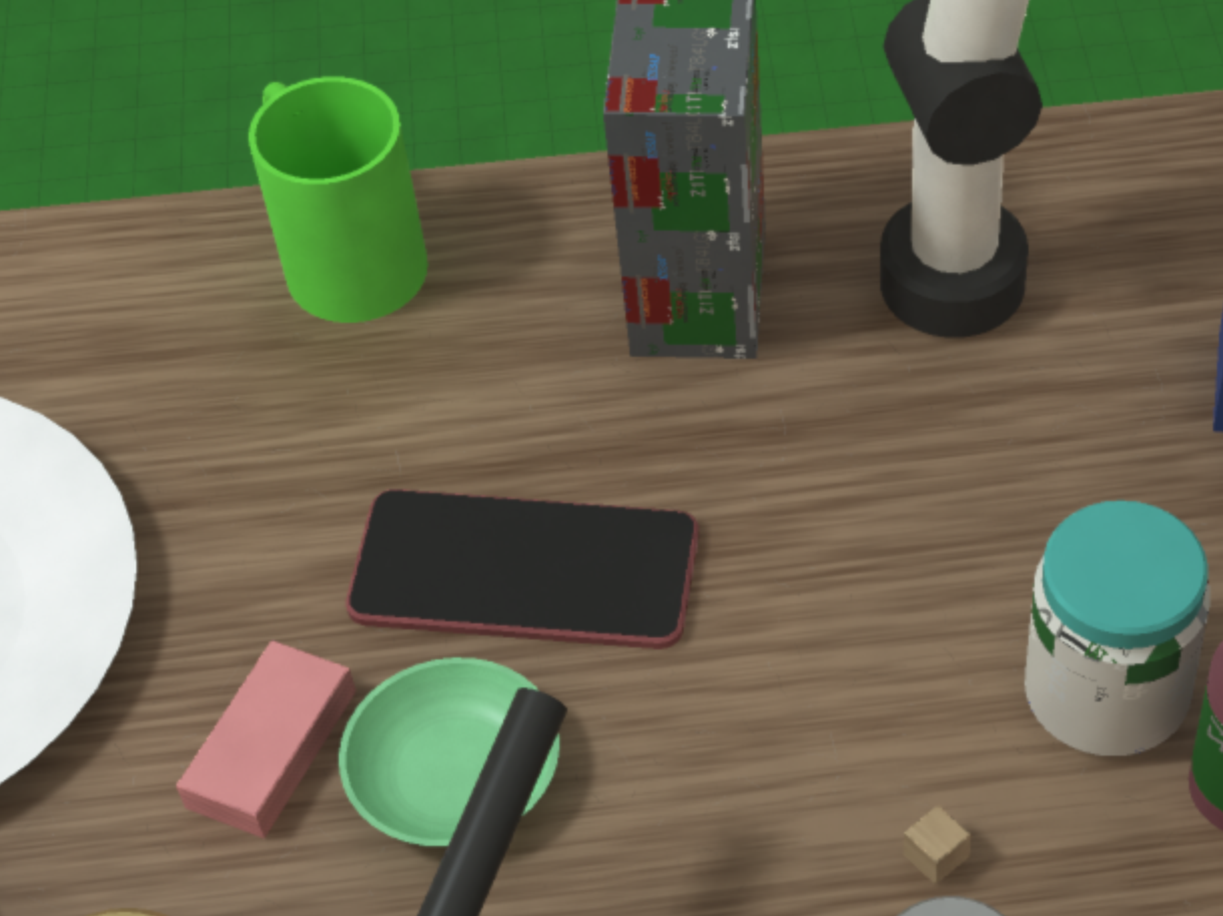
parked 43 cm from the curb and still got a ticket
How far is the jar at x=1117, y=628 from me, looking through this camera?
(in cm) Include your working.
Real span ≈ 7.3 cm
Opposite edges: (1030, 611), (1202, 644)
Span in pixels = sqrt((1202 - 1030)^2 + (644 - 611)^2) = 175 px
Focal length ≈ 2550 px
Depth = focal length * real span / span in pixels = 2550 * 7.3 / 175 = 106.4 cm
